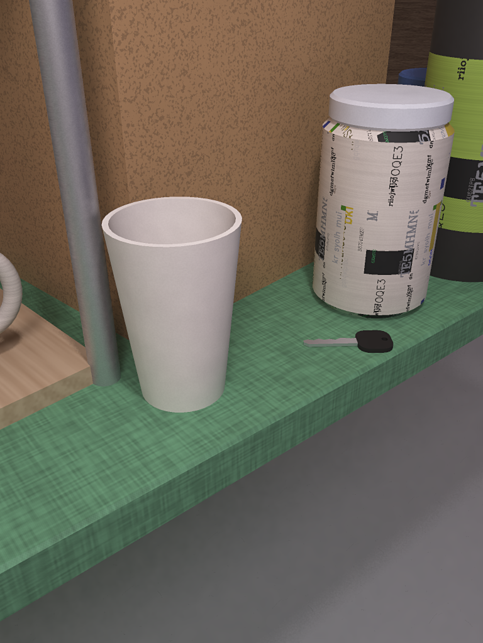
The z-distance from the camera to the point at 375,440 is 121.7 cm.
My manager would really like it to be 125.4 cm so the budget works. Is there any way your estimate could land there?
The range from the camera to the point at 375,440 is 121.7 cm.
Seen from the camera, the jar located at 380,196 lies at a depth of 35.8 cm.
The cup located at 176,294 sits 27.6 cm from the camera.
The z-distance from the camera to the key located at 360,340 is 37.7 cm.
